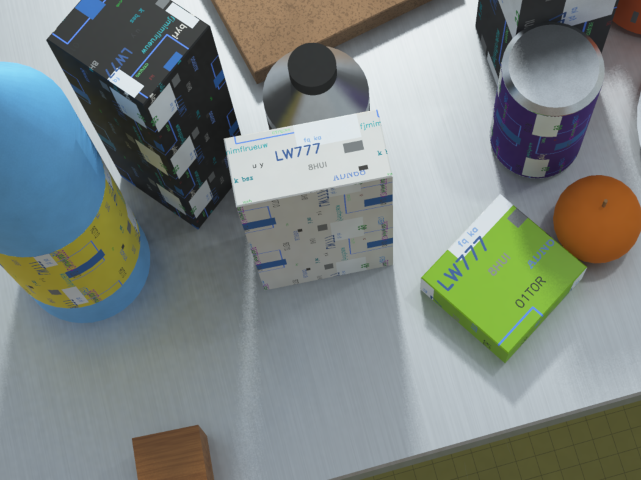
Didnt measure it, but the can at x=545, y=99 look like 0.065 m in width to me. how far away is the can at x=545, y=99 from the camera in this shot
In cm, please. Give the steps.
True size: about 6.3 cm
Edges: (497, 88), (592, 112)
Apparent size = sqrt((592 - 497)^2 + (112 - 88)^2) = 98 px
Focal length: about 1360 px
Depth = focal length * true size / apparent size = 1360 * 6.3 / 98 = 87.4 cm
